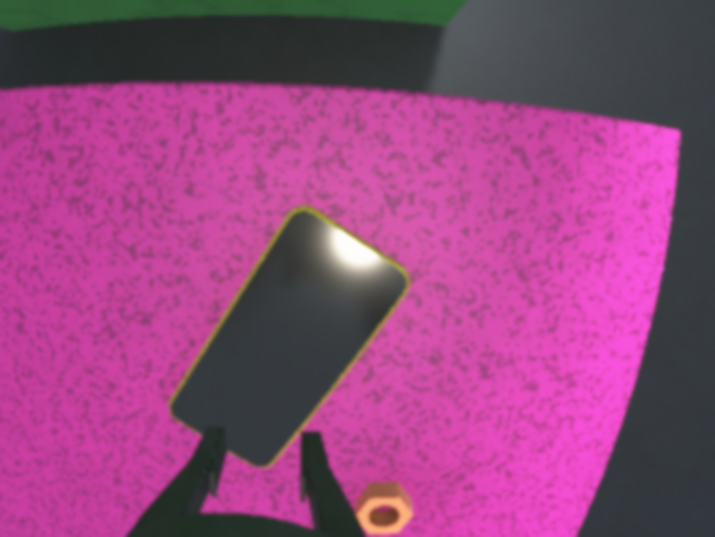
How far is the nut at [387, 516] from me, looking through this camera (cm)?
31 centimetres.
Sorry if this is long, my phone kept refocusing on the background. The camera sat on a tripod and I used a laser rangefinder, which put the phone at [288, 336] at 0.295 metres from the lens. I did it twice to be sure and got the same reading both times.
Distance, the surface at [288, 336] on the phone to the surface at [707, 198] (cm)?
149.4 centimetres.
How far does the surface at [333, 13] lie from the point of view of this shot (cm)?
110.6 centimetres.
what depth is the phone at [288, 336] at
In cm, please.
29.5 centimetres.
